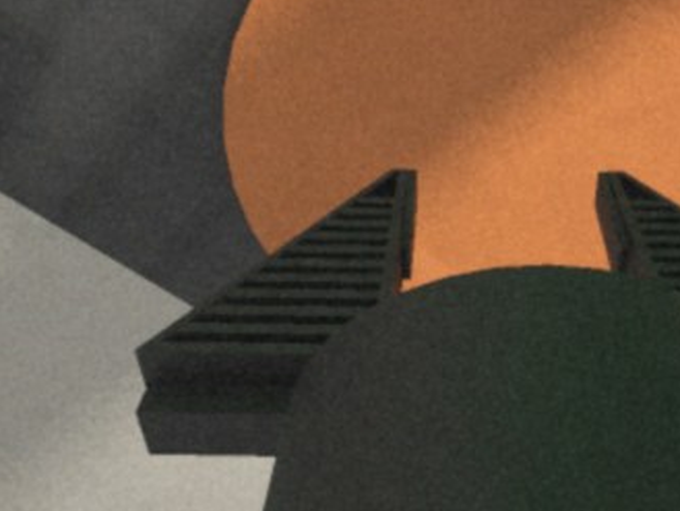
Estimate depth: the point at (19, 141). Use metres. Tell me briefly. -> It's about 0.344 m away.
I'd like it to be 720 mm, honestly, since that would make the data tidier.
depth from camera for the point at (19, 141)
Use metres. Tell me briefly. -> It's about 0.344 m away.
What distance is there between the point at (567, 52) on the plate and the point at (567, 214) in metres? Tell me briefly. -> roughly 0.075 m
